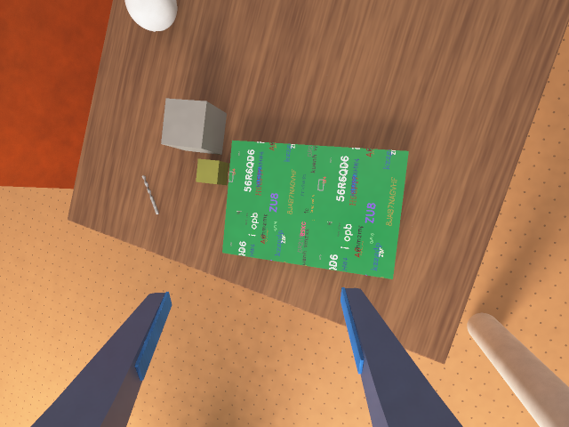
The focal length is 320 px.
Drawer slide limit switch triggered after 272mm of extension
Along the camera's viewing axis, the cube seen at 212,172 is 443mm out.
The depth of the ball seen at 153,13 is 435mm.
